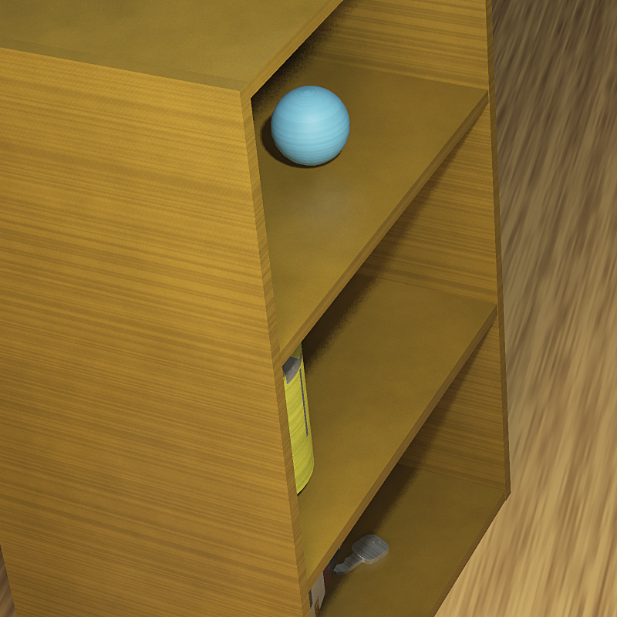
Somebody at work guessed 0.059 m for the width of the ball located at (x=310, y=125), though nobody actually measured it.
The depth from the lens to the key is 1.248 m.
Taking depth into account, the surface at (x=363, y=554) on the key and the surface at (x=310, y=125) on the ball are 0.307 m apart.
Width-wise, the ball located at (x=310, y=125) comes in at 0.039 m.
